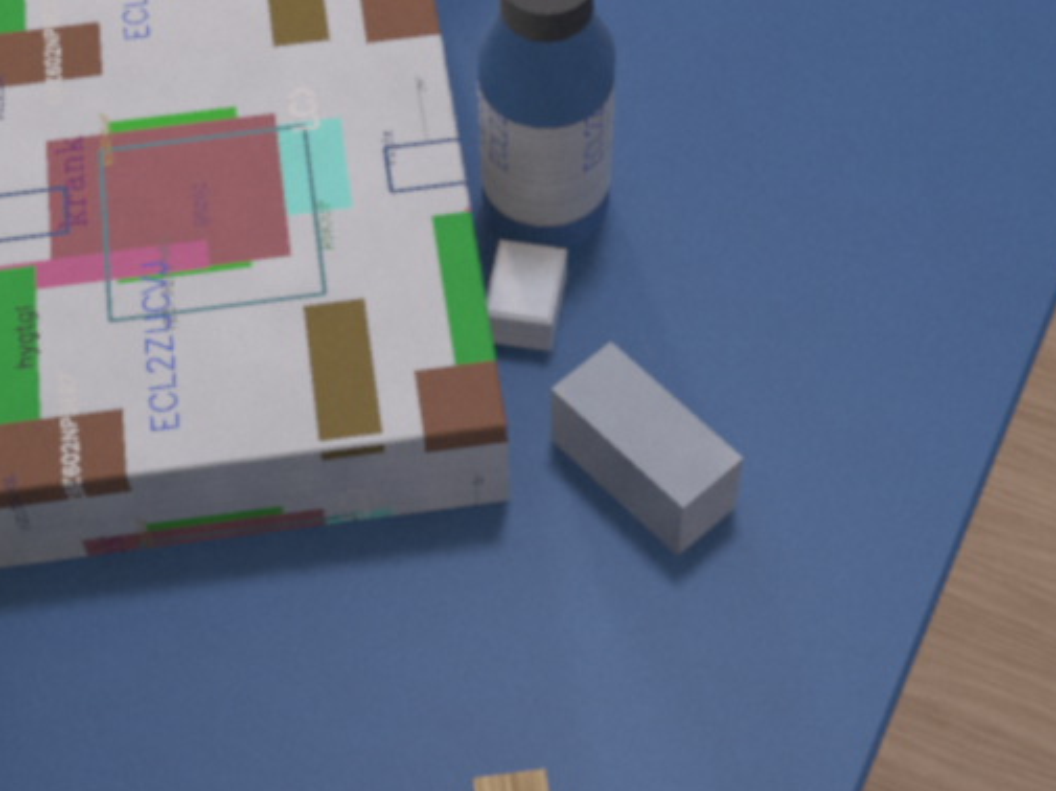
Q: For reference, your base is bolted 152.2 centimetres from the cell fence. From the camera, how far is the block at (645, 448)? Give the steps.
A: Actual size ≈ 6.7 cm
Opposite edges: (569, 377), (722, 518)
Size in pixels = √((722 - 569)² + (518 - 377)²) = 208 px
Focal length ≈ 2150 px
Depth = focal length × actual size / size in pixels = 2150 × 6.7 / 208 = 69.3 cm
